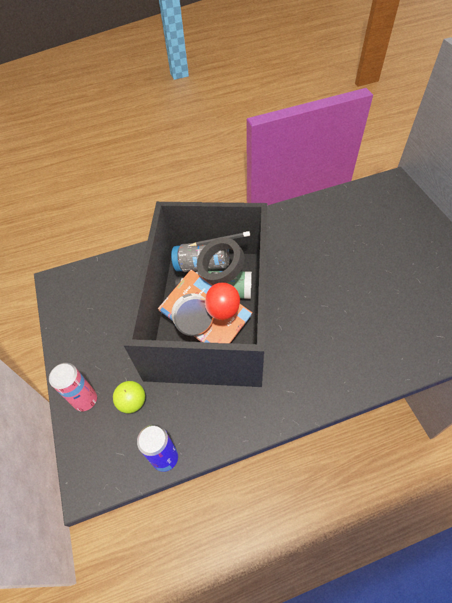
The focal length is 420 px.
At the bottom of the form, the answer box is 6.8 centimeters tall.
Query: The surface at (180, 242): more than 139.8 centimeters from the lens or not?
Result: No
